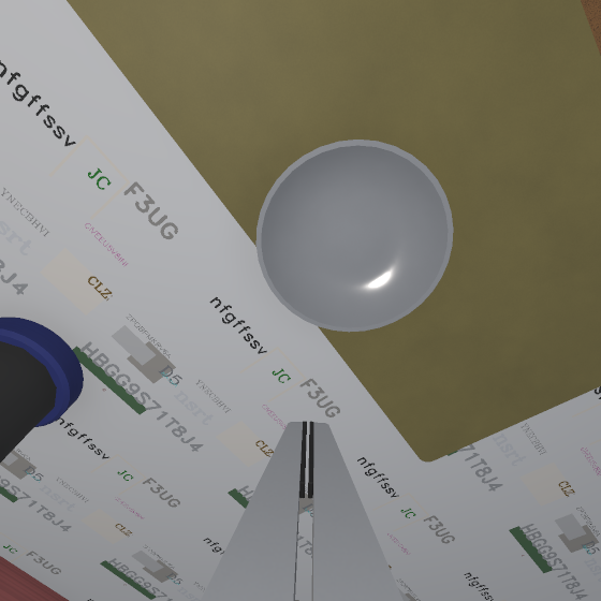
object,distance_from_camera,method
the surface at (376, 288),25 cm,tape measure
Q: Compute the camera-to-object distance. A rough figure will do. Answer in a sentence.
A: I'll go with the given 25 cm.
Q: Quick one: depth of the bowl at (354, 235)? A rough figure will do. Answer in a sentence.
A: It's 24 cm away.
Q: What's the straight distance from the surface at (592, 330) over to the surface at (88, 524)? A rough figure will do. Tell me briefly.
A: 48 cm
